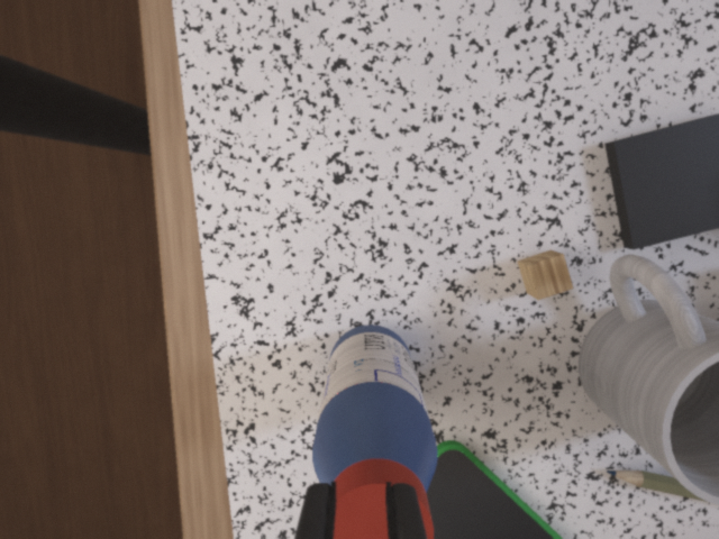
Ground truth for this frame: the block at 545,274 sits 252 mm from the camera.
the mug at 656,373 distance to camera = 212 mm
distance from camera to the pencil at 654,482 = 278 mm
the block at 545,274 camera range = 252 mm
